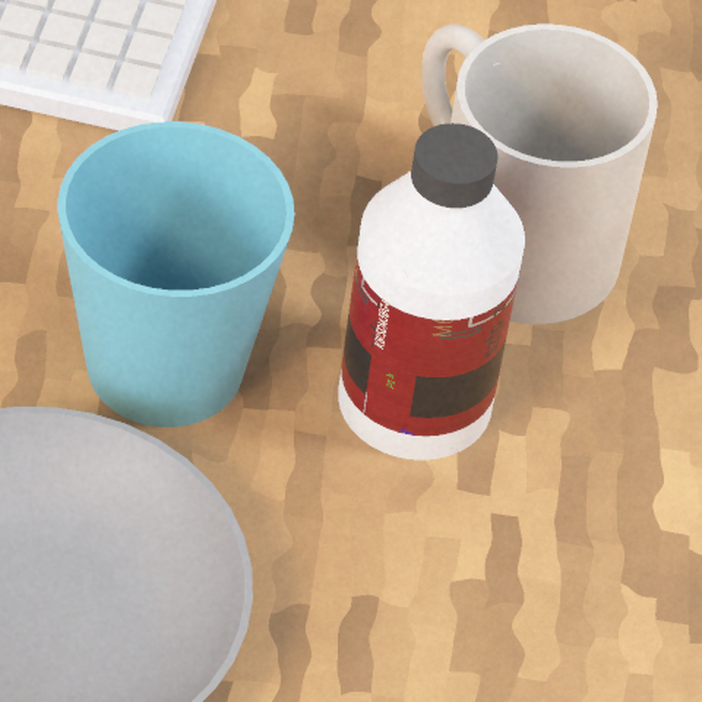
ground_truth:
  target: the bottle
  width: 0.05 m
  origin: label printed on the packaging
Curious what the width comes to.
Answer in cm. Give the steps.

True size ≈ 5.0 cm (your figure)
No estimate is needed, so the answer is 5.0 cm.
